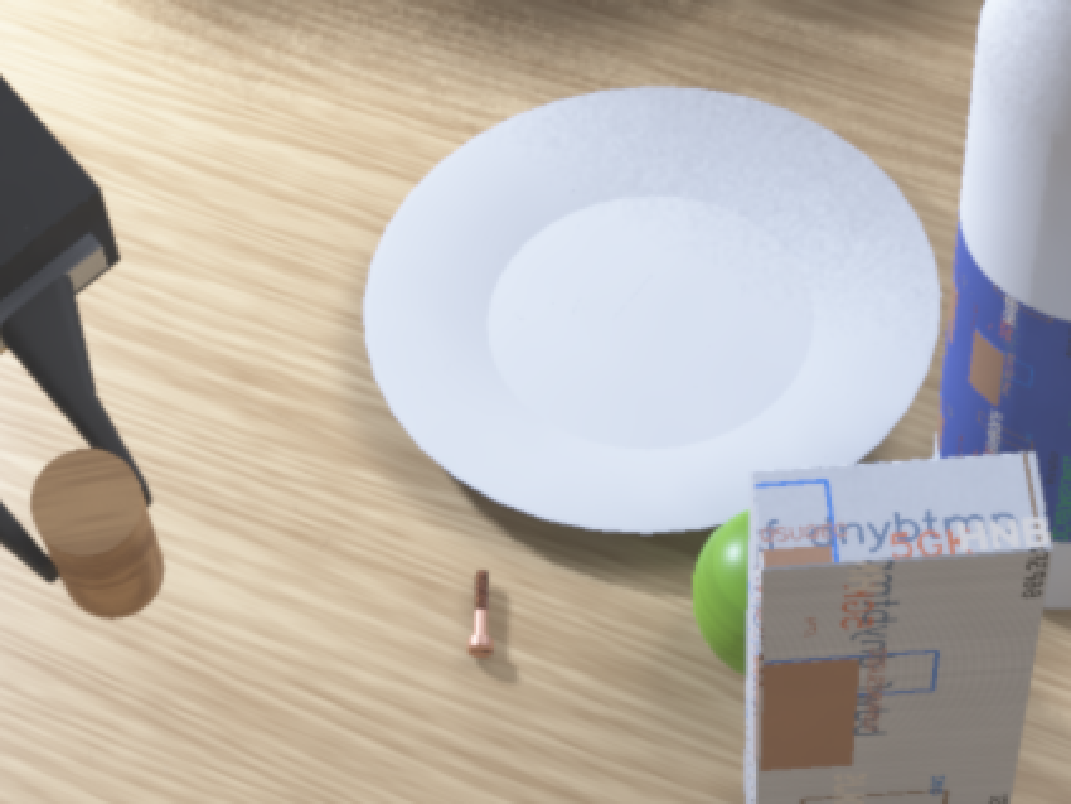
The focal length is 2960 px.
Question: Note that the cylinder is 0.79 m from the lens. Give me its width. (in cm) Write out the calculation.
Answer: Depth: about 79.0 cm (from the question)
Opposite edges: (52, 556), (148, 510)
Size in pixels = sqrt((148 - 52)^2 + (556 - 510)^2) = 106 px
Actual size = depth * size in pixels / focal length = 79.0 * 106 / 2960 = 2.8 cm
